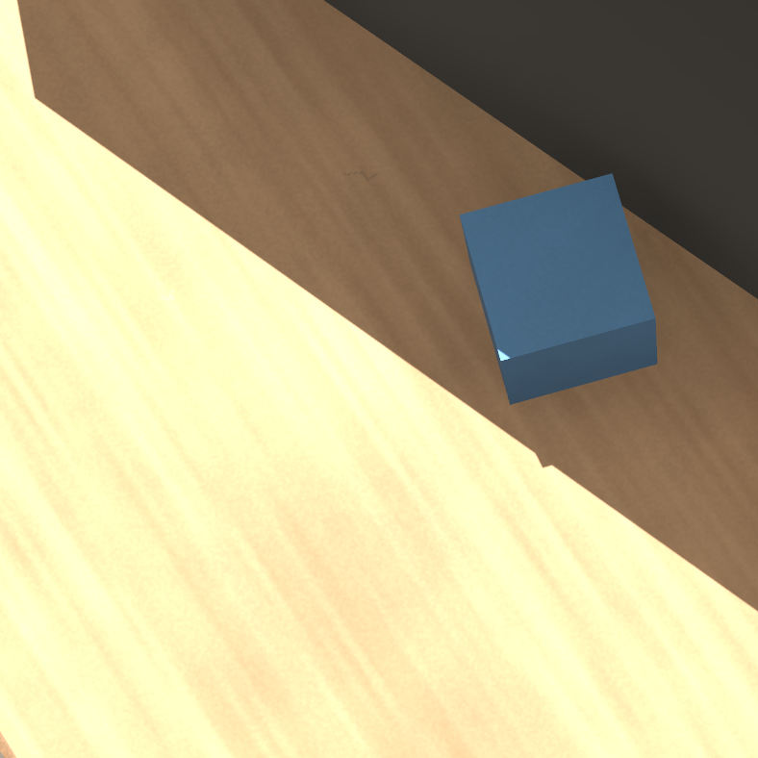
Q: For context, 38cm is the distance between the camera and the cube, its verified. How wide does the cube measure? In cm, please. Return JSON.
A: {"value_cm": 2}
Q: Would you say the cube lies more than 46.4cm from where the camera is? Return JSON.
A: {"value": false}
